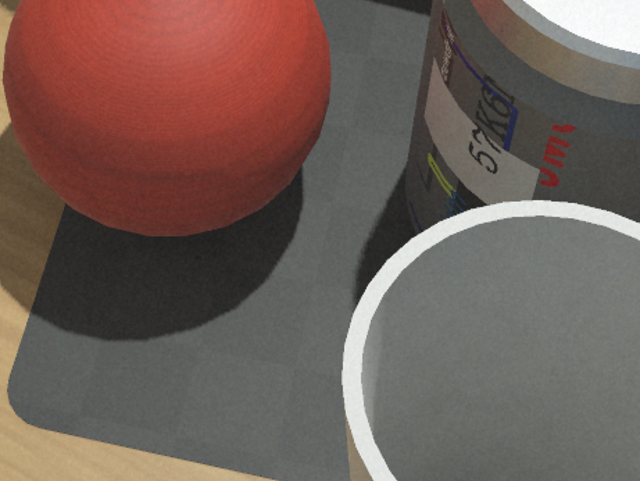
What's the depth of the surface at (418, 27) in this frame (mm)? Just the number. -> 455
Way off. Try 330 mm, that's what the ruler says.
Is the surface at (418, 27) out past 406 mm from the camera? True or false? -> false
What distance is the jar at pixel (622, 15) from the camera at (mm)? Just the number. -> 236
